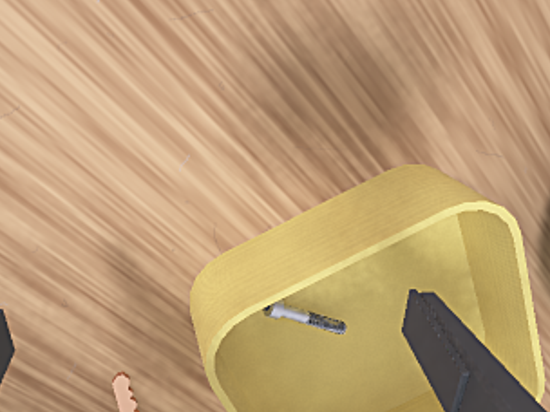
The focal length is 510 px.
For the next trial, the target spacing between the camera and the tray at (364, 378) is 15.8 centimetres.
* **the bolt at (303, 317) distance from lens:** 18.3 centimetres
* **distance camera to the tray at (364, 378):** 21.4 centimetres
